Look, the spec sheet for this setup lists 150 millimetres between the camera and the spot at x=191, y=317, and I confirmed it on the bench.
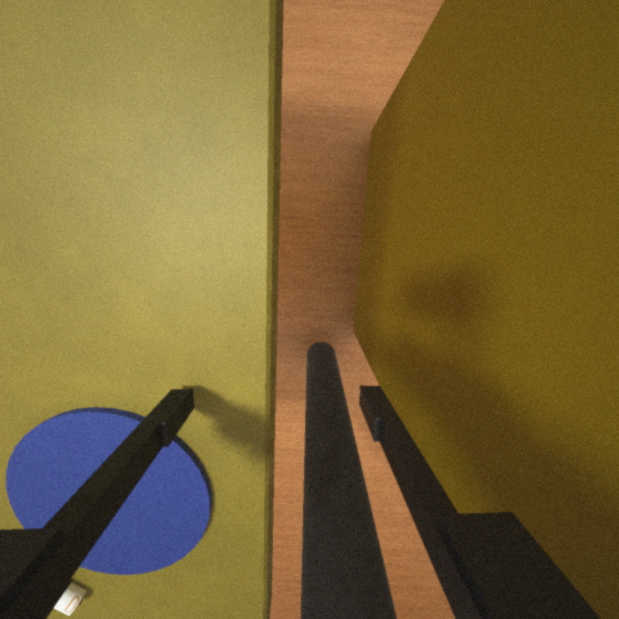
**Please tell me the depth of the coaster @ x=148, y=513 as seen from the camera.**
175 millimetres

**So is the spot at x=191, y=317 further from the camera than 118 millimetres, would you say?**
Yes

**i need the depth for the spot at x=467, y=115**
325 millimetres

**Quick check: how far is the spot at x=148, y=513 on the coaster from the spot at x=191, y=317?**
132 millimetres

